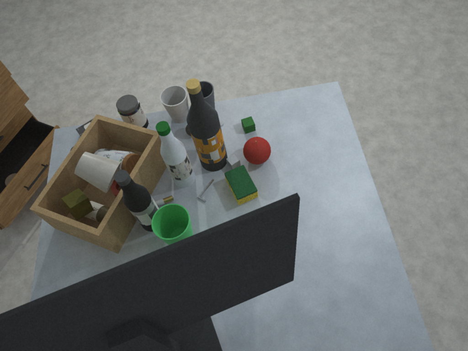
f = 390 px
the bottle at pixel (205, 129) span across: 0.073 metres
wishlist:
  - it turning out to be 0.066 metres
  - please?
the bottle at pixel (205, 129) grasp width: 0.073 metres
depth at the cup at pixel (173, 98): 1.159 metres
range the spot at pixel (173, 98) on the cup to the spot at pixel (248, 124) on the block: 0.24 metres
